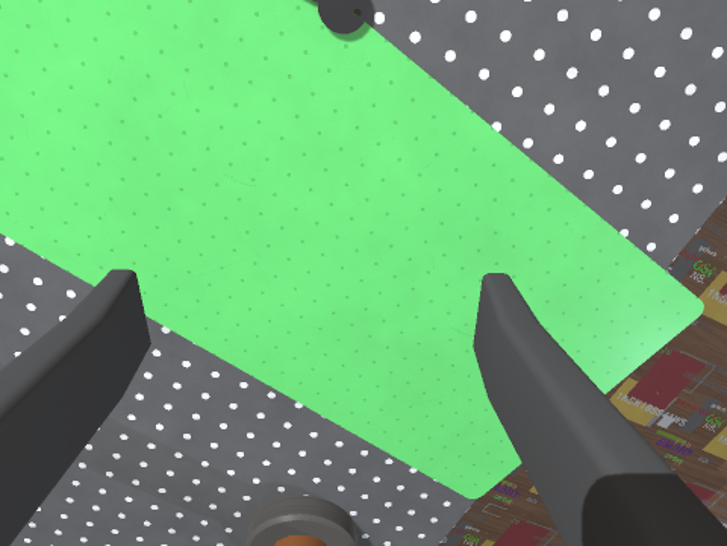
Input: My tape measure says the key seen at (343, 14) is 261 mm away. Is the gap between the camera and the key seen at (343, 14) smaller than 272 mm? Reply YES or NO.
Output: YES.
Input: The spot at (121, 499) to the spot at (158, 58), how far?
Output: About 310 mm.
